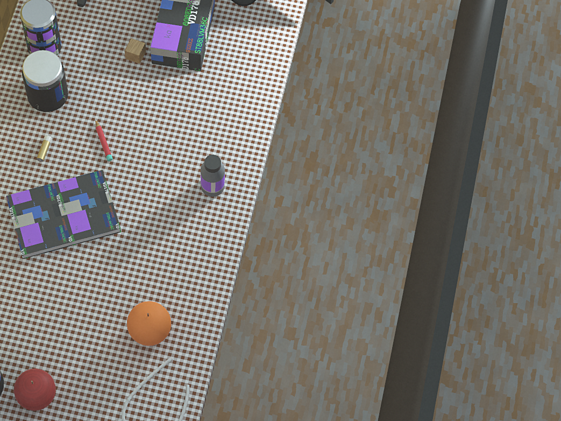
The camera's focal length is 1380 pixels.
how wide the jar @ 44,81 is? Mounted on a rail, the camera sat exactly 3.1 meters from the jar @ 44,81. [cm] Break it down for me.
Depth = 310.0 cm, as given
Endpoints: (25, 85), (65, 76)
Apparent span = √((65 - 25)² + (85 - 76)²) = 41 px
Real span = depth · apparent span / focal length = 310.0 · 41 / 1380 = 9.2 cm
